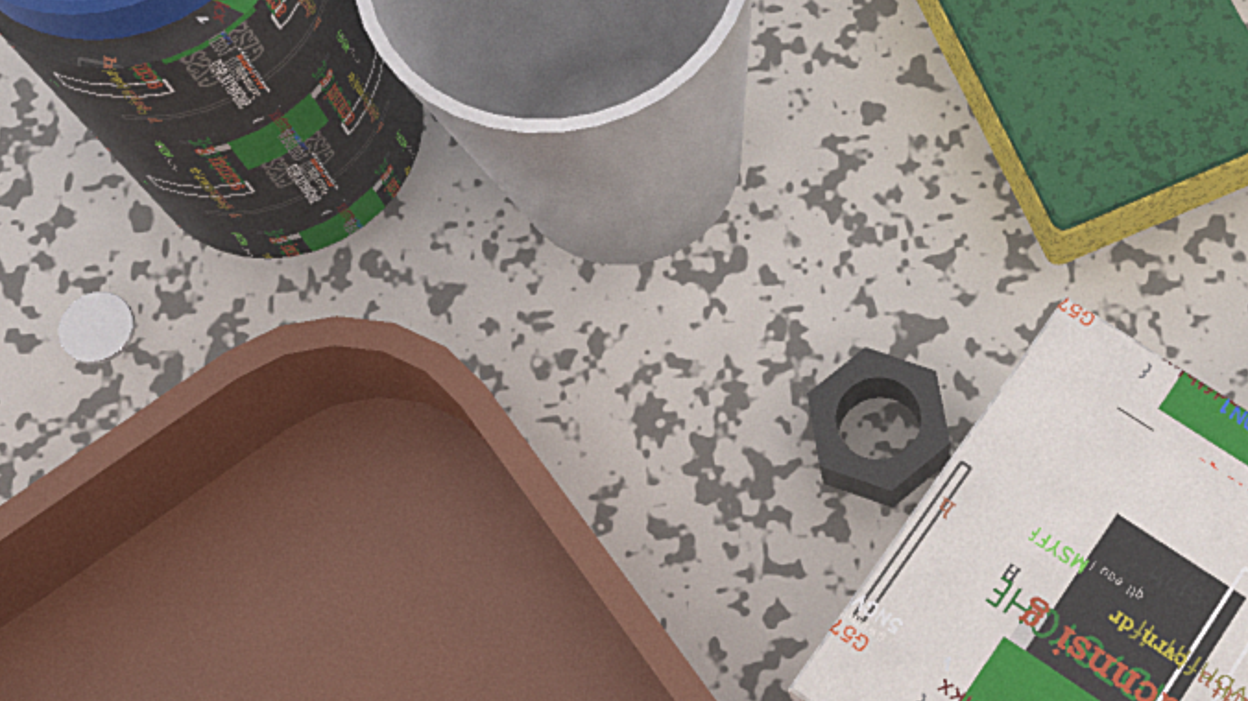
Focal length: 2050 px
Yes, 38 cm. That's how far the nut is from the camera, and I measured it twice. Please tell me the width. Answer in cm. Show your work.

Depth = 38.0 cm (your figure)
Edges: (814, 440), (944, 414)
Span in the image = √((944 - 814)² + (440 - 414)²) = 133 px
Real span = depth · span in the image / focal length = 38.0 · 133 / 2050 = 2.5 cm
